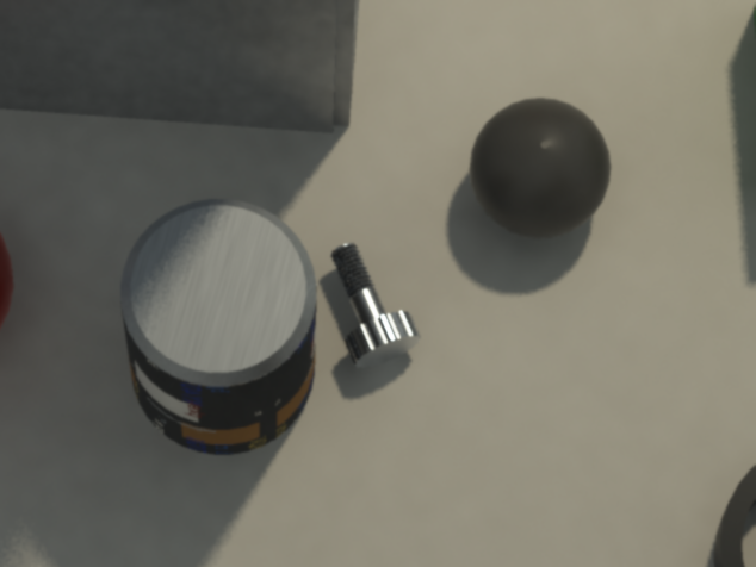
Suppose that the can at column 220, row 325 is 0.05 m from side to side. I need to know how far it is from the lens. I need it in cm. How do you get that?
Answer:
True span ~ 5.0 cm (as stated)
Opposite edges: (124, 326), (315, 326)
Span in the image = 315 - 124 = 191 px
Focal length ~ 3760 px
Depth = focal length * true span / span in the image = 3760 * 5.0 / 191 = 98.4 cm
